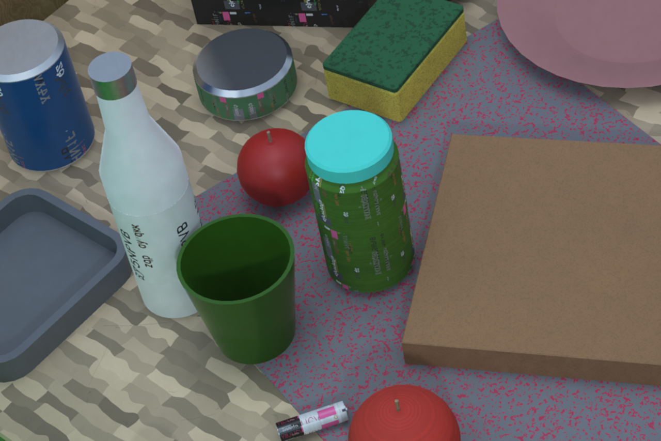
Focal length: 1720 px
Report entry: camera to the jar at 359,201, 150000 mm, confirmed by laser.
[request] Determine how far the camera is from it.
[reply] Roughly 1212 mm. The 150000 mm figure must have the wrong number or unit.
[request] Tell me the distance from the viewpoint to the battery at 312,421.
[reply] 1203 mm.
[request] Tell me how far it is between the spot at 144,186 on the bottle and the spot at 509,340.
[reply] 278 mm.
